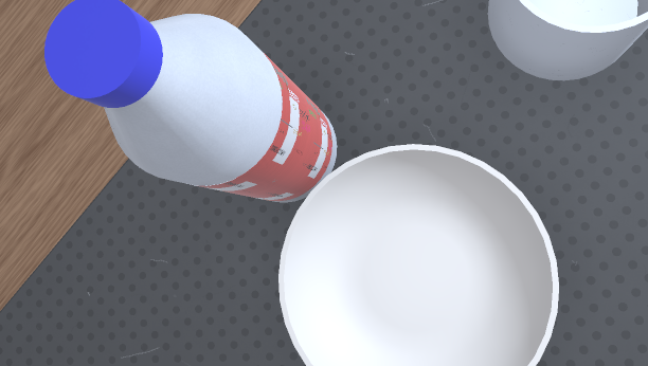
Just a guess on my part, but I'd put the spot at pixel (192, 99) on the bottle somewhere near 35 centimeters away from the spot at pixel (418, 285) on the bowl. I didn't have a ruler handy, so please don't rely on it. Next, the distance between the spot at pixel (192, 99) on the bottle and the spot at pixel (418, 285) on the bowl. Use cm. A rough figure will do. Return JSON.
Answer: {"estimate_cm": 19}
